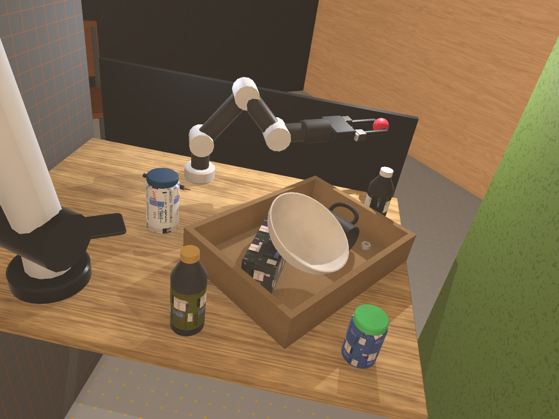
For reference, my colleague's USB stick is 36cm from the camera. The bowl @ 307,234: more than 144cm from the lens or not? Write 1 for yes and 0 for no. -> 0
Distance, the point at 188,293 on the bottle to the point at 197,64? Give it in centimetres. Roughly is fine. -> Around 355cm.
